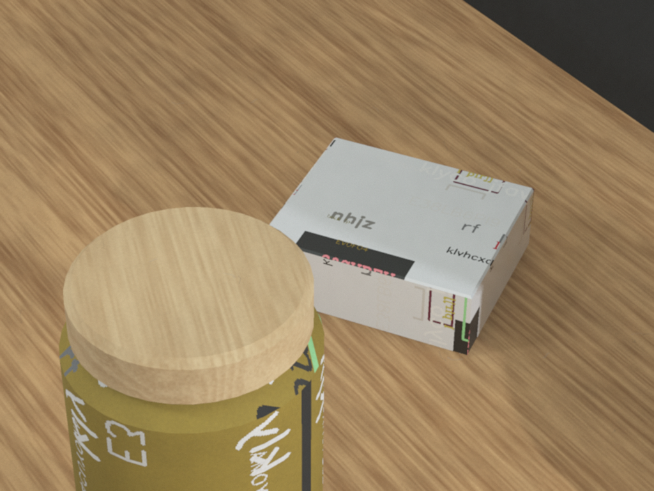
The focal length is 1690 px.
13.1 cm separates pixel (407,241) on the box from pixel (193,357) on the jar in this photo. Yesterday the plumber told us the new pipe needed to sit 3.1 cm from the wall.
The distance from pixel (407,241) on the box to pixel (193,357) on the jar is 13.1 cm.
